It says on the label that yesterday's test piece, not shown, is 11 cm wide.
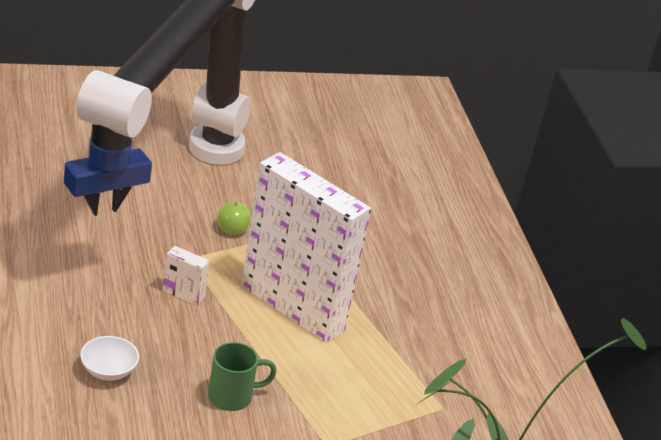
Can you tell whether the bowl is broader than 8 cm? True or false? true
